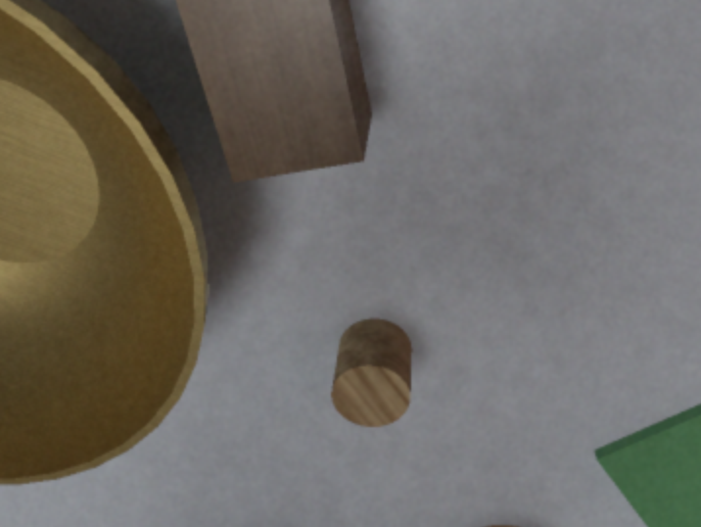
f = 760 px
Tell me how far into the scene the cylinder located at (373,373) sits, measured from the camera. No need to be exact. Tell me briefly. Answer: Looks like 0.27 m.
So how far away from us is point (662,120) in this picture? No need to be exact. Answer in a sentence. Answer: The depth is 0.24 m.
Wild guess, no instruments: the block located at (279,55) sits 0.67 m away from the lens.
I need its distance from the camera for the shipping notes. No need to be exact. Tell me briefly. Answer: 0.2 m or so.
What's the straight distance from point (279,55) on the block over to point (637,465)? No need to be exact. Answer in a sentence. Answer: That's roughly 0.22 m.
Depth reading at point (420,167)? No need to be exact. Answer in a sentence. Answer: Point (420,167) sits about 0.26 m away.
